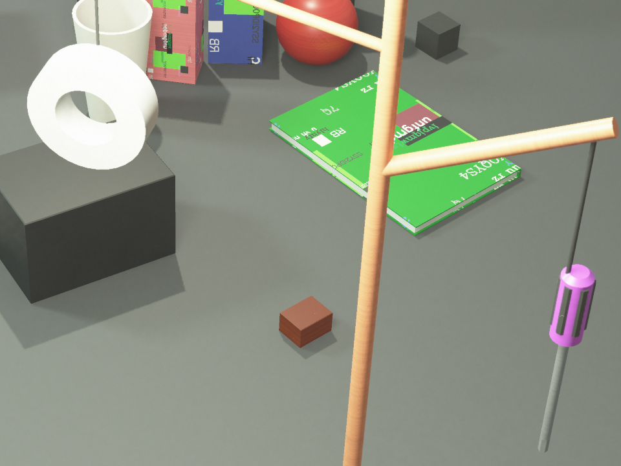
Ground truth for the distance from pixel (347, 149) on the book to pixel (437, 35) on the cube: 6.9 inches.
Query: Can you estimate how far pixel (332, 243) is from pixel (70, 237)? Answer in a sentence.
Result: Measured point to point, pixel (70, 237) and pixel (332, 243) are 8.5 inches apart.
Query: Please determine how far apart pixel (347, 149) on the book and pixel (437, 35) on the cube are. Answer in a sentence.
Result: A string stretched from pixel (347, 149) on the book to pixel (437, 35) on the cube would measure 6.9 inches.
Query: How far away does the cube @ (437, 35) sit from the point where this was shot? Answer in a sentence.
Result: Seen from the camera, the cube @ (437, 35) lies at a depth of 59.9 inches.
